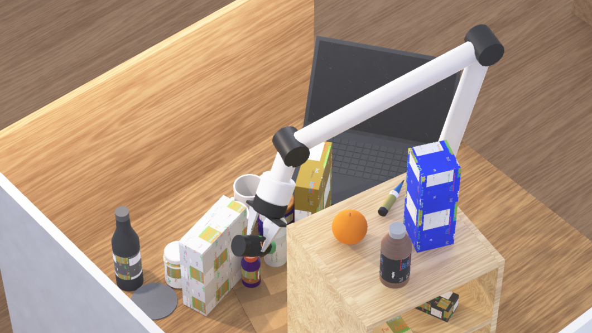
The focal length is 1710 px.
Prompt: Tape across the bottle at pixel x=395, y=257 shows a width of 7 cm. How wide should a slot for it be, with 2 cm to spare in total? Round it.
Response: 9 cm

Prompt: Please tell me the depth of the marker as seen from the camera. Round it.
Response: about 420 cm

